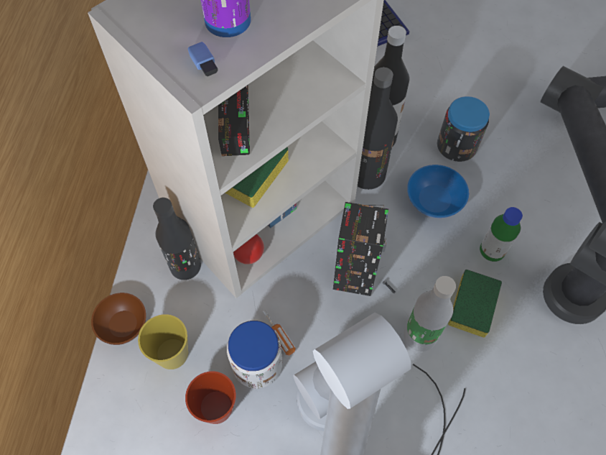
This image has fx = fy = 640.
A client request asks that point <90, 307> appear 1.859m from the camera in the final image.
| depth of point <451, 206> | 1.28m. |
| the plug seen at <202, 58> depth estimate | 0.734m. |
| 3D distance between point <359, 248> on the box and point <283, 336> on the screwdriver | 0.228m. |
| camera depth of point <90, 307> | 1.491m. |
